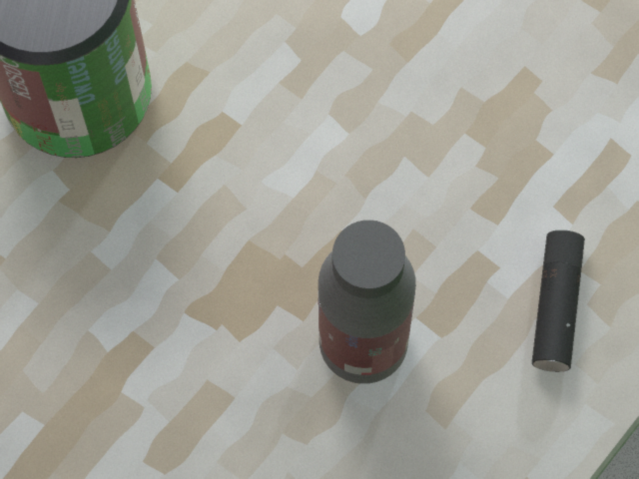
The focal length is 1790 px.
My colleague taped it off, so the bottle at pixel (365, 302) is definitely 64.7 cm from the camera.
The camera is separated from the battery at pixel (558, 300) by 72.1 cm.
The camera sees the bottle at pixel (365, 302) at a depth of 64.7 cm.
